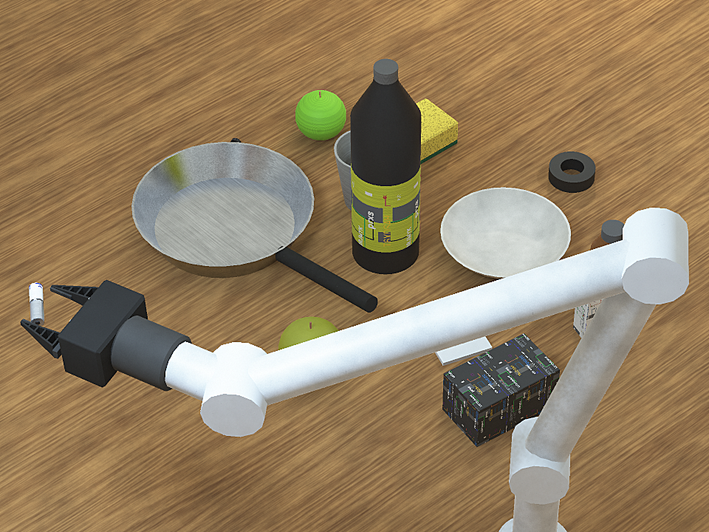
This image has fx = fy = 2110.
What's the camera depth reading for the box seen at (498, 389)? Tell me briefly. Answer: Around 2.51 m.
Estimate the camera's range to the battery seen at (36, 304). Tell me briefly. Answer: Looks like 2.19 m.
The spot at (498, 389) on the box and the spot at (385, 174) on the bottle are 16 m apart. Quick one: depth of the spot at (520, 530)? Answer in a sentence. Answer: That's 2.35 m.
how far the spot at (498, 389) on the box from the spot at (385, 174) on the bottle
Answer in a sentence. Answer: I think there's been a mix-up: it looks like 0.31 m, not 16 m.
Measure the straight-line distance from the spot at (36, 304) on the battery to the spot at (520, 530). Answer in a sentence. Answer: It's about 0.6 m.
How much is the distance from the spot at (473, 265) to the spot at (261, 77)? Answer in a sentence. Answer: They're about 0.49 m apart.
